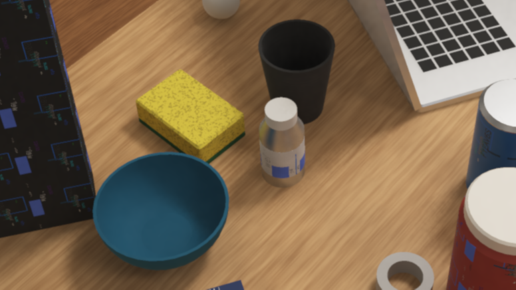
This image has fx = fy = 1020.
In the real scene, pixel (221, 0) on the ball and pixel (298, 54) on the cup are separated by 13.2 cm, point to point.
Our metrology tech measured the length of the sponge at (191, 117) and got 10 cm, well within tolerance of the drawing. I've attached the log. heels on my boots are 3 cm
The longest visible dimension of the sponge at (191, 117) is 10 cm.
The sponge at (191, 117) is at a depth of 100.5 cm.
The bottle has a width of 4.1 cm.
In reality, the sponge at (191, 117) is 6.7 cm wide.
